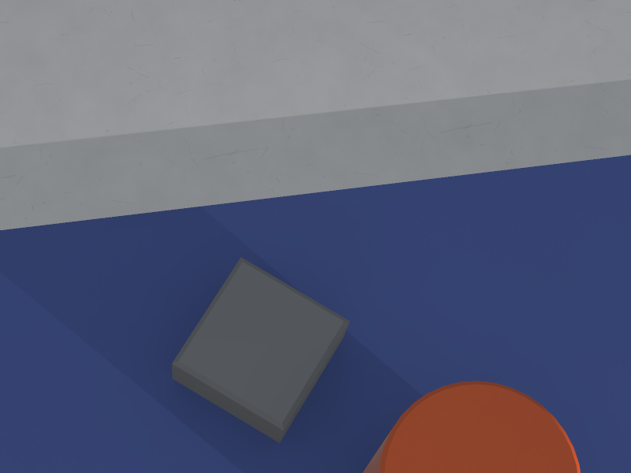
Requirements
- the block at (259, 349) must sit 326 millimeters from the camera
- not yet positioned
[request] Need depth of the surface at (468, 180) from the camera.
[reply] It's 412 millimeters away.
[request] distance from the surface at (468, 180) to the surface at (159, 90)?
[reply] 1703 millimeters
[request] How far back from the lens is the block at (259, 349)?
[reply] Around 370 millimeters.
